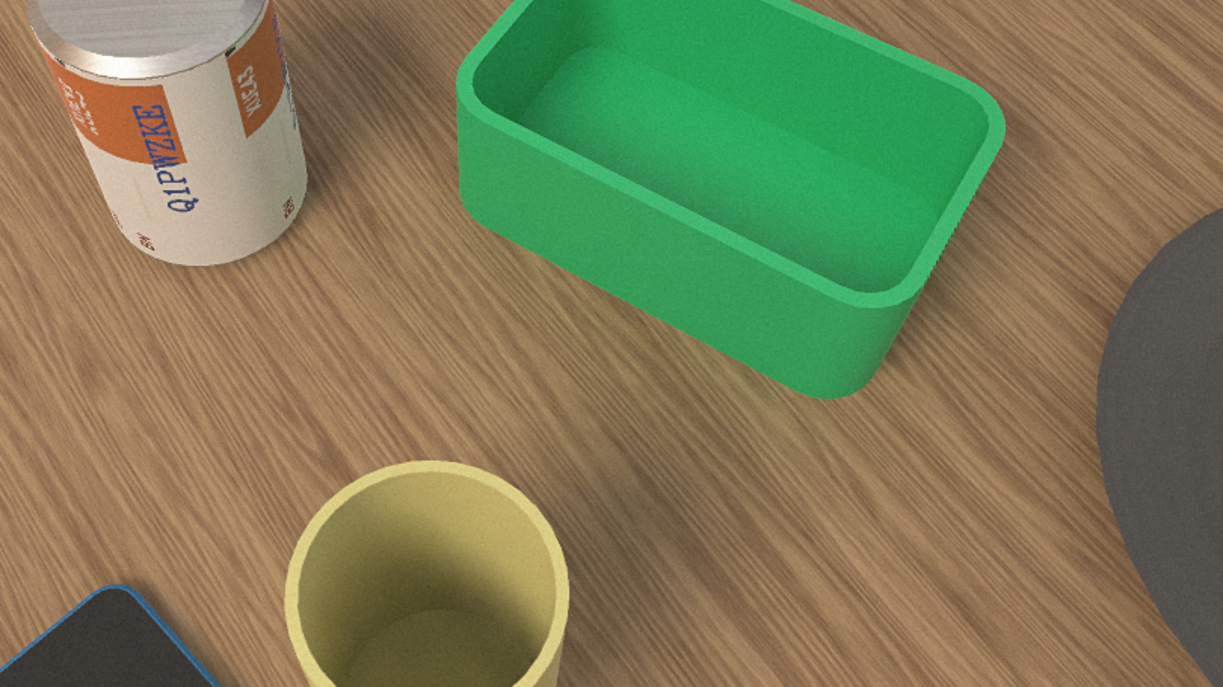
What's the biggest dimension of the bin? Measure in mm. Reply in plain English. around 170mm
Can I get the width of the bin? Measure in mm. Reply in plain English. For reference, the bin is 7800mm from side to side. It looks closer to 120mm, so I'd double-check that 7800mm.
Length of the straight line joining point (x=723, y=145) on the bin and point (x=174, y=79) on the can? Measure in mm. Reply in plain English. approx 217mm
